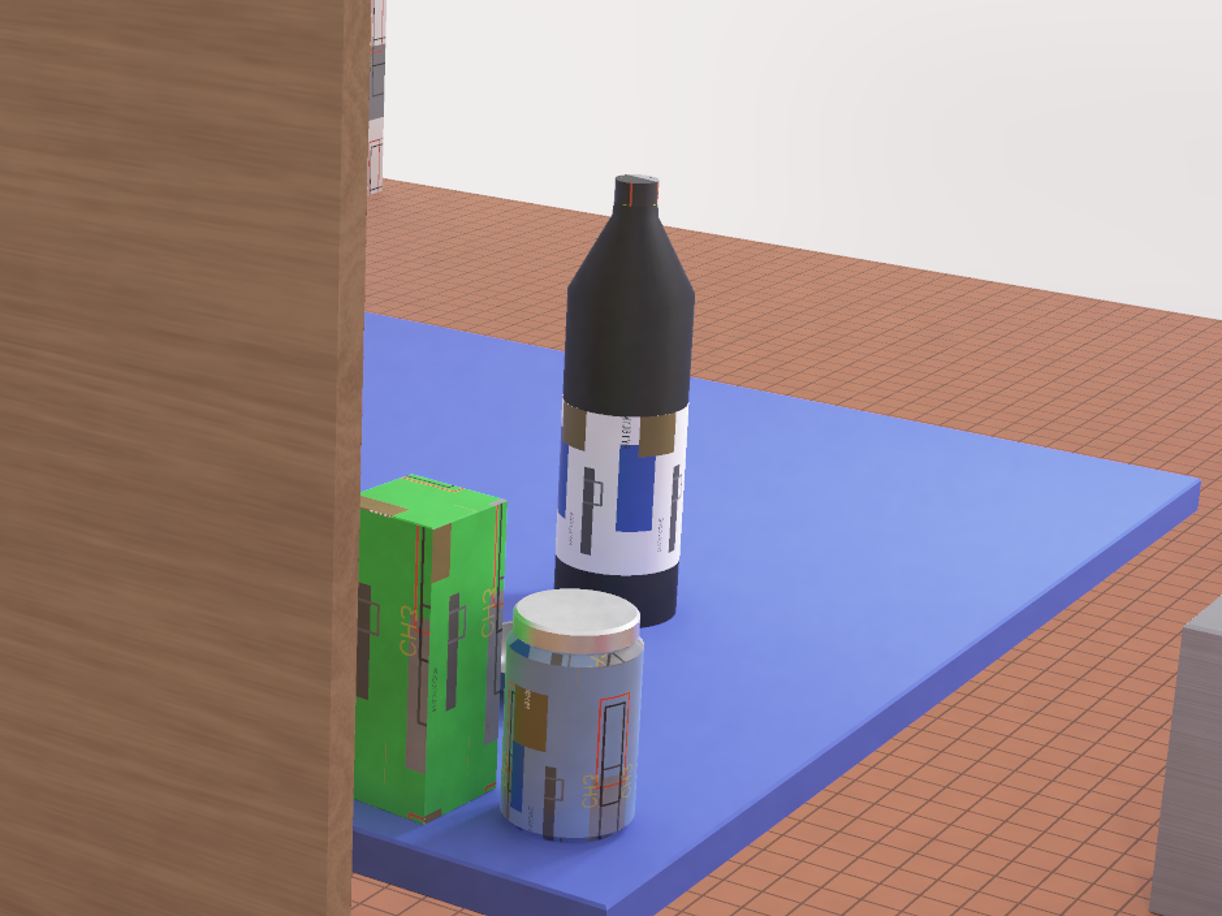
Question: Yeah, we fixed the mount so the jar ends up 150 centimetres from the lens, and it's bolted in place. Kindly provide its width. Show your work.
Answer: Distance from the camera ≈ 150.0 cm (as stated)
Edge pixels: (504, 712), (639, 719)
Size in the image = √((639 - 504)² + (719 - 712)²) = 135 px
Focal length ≈ 2840 px
True size = distance from the camera · size in the image / focal length = 150.0 · 135 / 2840 = 7.1 cm
